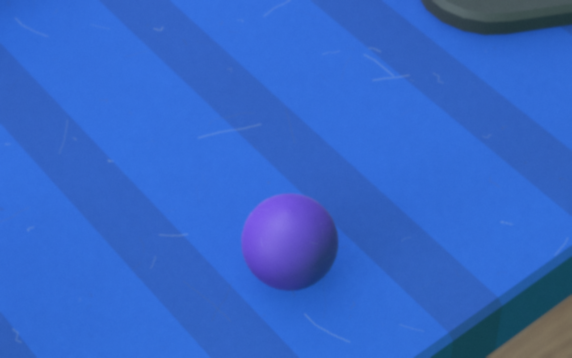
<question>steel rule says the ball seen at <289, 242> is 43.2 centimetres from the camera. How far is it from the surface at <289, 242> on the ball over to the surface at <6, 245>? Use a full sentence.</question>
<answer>The segment joining the surface at <289, 242> on the ball and the surface at <6, 245> has a length of 10.5 centimetres.</answer>
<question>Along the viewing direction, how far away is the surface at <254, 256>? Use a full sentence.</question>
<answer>In camera coordinates, the surface at <254, 256> has a depth of 43.7 centimetres.</answer>
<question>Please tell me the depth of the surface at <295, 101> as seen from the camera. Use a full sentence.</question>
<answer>Measured from the camera, the surface at <295, 101> is 51.2 centimetres away.</answer>
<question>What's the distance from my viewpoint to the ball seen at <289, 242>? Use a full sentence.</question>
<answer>The depth of the ball seen at <289, 242> is 43.2 centimetres.</answer>
